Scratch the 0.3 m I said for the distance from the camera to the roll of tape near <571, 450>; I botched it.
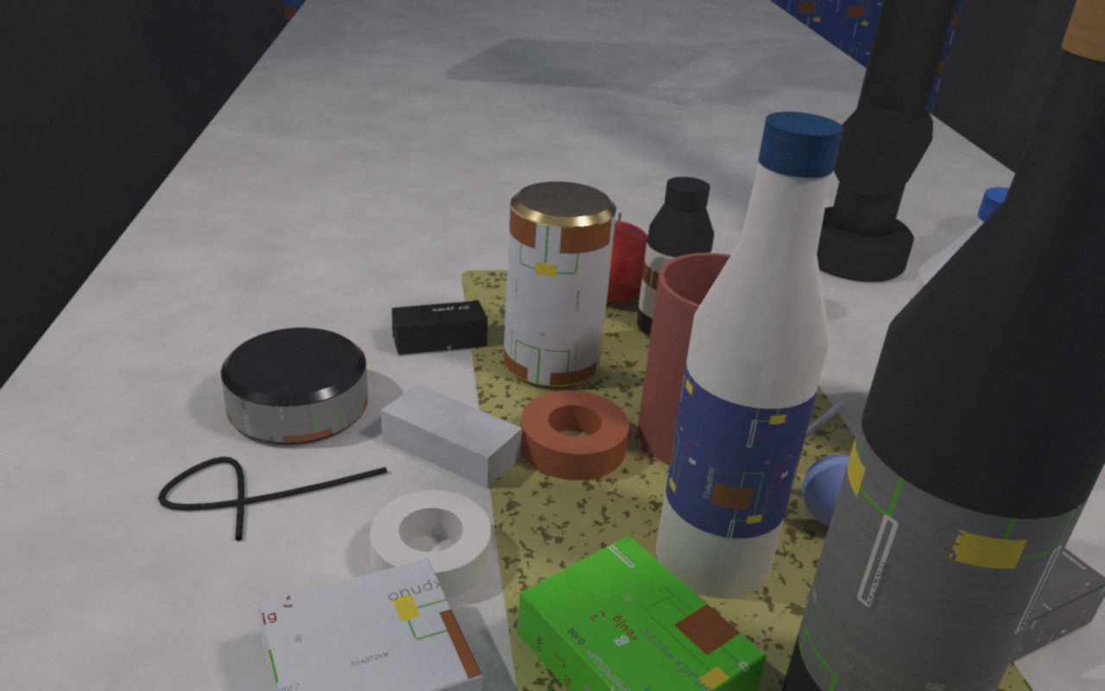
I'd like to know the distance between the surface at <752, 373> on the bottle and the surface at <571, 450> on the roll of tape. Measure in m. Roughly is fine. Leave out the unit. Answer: 0.16
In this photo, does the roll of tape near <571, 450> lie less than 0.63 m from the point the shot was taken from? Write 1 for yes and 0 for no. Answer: 1
